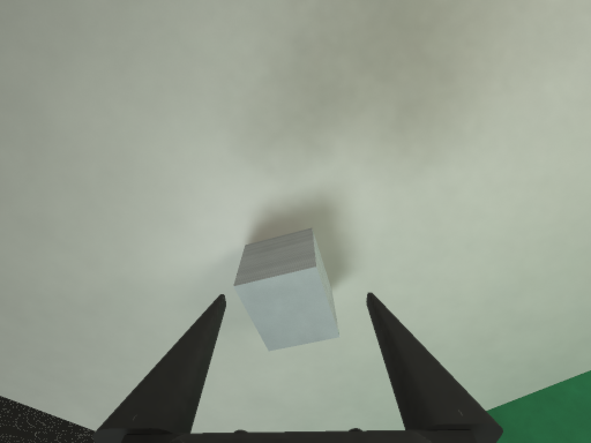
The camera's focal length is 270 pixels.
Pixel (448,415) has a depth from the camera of 9 cm.
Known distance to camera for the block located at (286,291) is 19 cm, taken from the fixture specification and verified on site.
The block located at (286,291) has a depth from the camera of 19 cm.
